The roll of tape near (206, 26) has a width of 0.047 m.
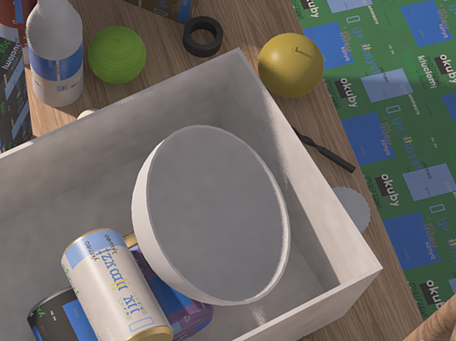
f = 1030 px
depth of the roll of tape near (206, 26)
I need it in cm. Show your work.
True span = 4.7 cm (your figure)
Endpoints: (183, 33), (222, 40)
Span in the image = √((222 - 183)² + (40 - 33)²) = 40 px
Distance = focal length × true span / span in the image = 1030 × 4.7 / 40 = 121.0 cm
